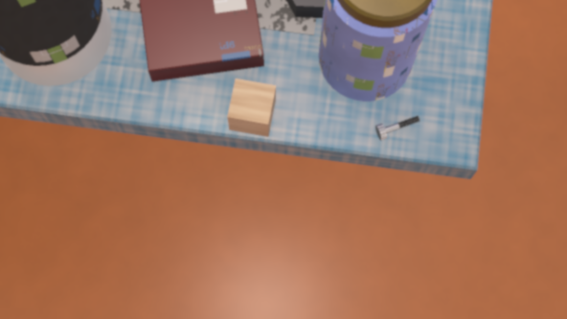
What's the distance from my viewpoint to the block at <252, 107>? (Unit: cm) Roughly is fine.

About 68 cm.

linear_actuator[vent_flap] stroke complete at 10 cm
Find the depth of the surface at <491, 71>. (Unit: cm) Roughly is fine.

About 169 cm.

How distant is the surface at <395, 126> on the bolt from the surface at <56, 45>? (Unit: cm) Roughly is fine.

About 25 cm.

